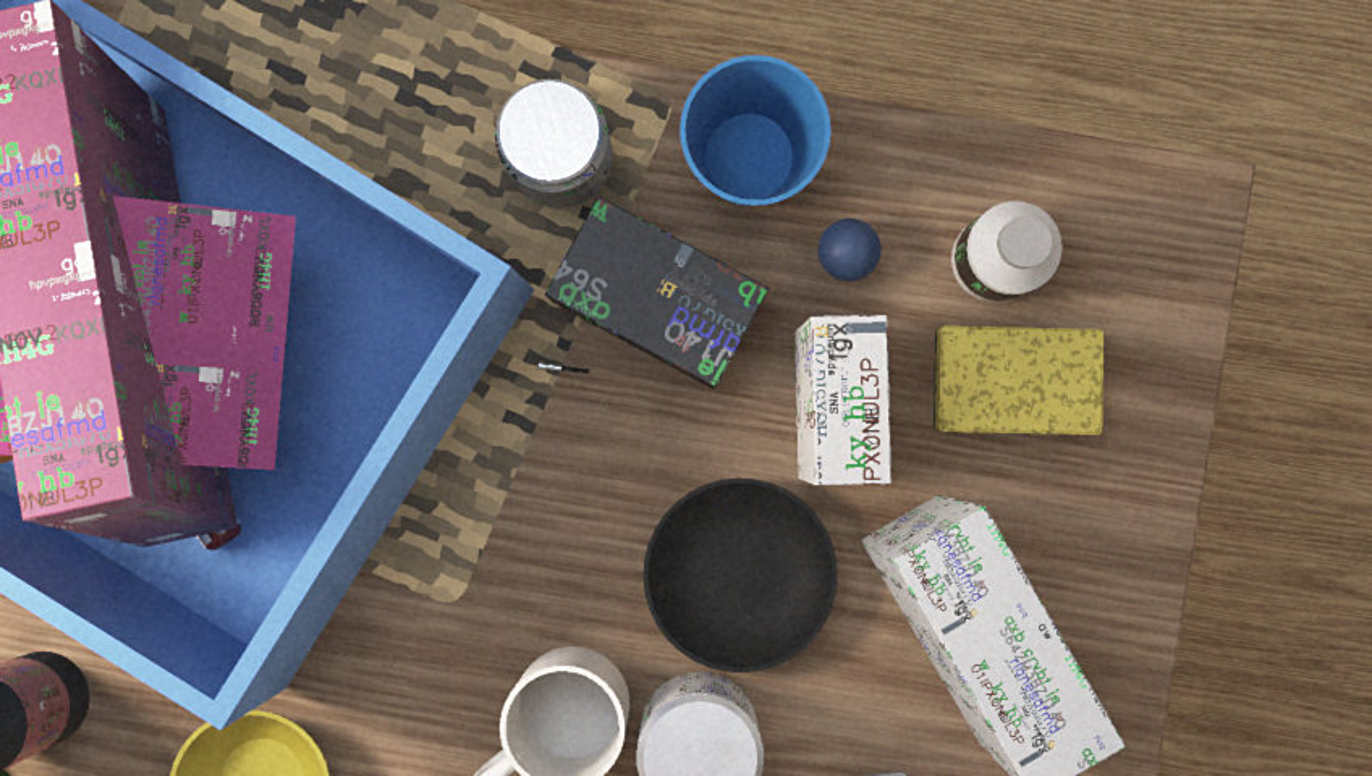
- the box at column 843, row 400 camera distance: 106 cm
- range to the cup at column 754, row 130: 122 cm
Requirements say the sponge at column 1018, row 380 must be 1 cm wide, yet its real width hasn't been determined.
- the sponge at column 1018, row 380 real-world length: 10 cm
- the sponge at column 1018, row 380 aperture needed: 6 cm
